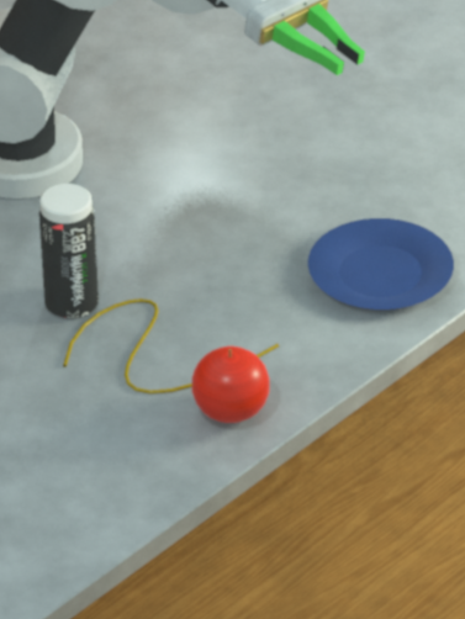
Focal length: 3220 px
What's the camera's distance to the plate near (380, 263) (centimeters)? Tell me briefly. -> Roughly 362 cm from the viewpoint.
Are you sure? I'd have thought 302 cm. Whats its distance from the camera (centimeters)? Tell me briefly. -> Maybe 362 cm.
